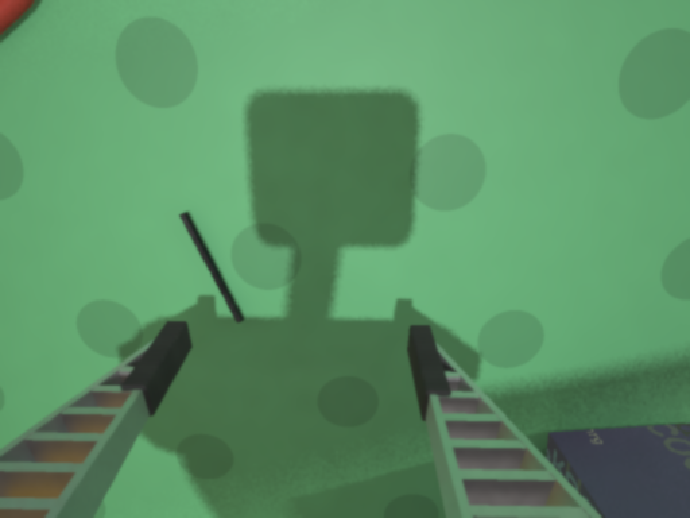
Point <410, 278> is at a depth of 5 inches.
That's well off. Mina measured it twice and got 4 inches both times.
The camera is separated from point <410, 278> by 4 inches.
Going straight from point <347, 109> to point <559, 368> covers 4 inches.
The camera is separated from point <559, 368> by 4 inches.
